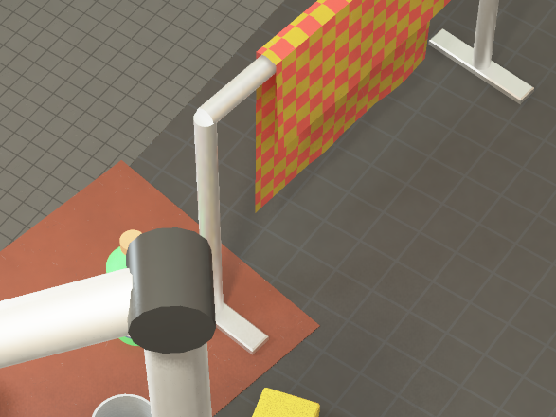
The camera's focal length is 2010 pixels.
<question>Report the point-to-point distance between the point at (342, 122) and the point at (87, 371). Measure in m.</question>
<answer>~0.45 m</answer>
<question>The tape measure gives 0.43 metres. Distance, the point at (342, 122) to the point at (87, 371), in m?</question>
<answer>0.43 m</answer>
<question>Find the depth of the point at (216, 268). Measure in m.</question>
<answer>~2.31 m</answer>
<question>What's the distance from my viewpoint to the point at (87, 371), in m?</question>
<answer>~2.36 m</answer>
